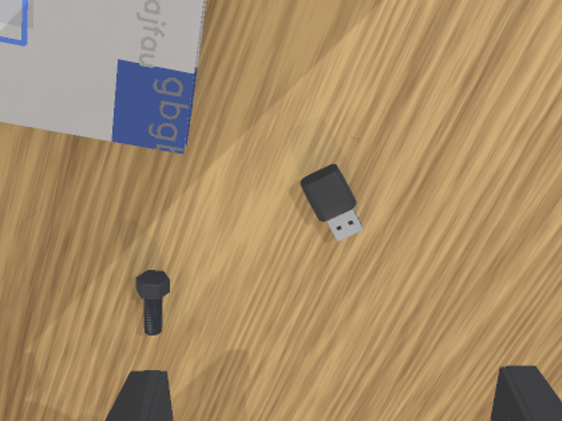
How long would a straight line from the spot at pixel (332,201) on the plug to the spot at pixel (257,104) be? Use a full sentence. The 3D distance between the spot at pixel (332,201) on the plug and the spot at pixel (257,104) comes to 4.8 centimetres.
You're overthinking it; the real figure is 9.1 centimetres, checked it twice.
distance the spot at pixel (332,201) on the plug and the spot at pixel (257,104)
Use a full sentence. A straight line from the spot at pixel (332,201) on the plug to the spot at pixel (257,104) would be 9.1 centimetres long.
